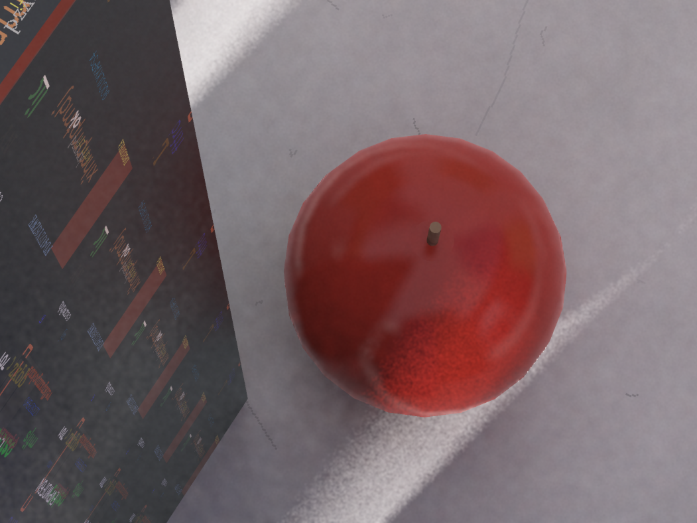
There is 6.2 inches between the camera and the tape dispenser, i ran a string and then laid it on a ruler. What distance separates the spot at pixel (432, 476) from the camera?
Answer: Approximately 17 inches.
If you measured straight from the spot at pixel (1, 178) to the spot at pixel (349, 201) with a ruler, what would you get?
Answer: Approximately 8.4 inches.
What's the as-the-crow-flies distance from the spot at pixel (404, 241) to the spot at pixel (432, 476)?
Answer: Approximately 2.9 inches.
